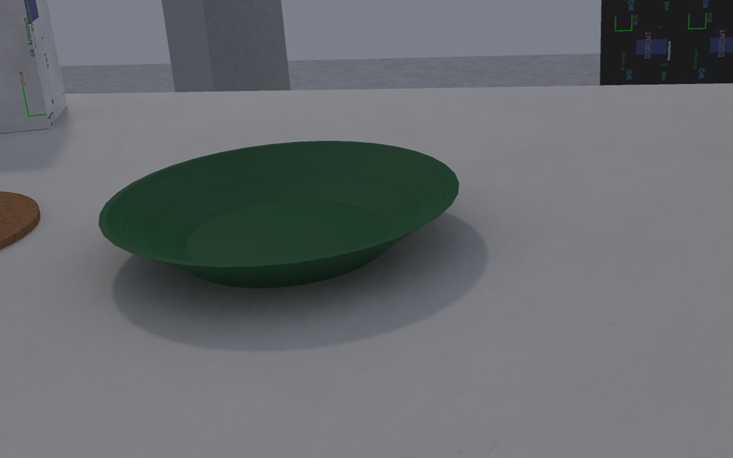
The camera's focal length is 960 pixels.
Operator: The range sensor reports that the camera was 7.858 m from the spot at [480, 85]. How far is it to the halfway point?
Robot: 3.929 m.
